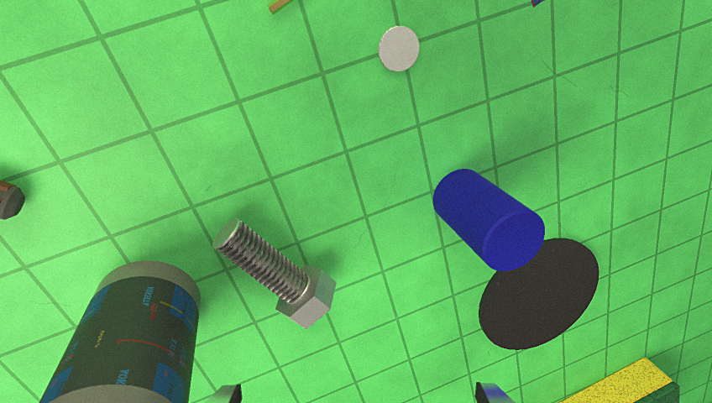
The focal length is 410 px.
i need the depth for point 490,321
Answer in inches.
approximately 12 inches
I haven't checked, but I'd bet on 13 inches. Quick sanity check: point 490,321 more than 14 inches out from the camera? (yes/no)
no
